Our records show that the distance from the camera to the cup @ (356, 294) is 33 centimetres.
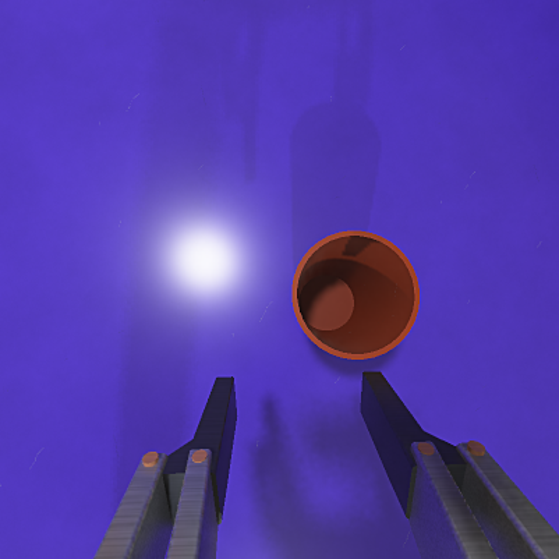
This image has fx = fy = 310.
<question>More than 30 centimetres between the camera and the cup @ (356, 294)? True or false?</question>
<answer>True.</answer>
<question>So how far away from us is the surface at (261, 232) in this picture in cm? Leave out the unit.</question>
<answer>35</answer>
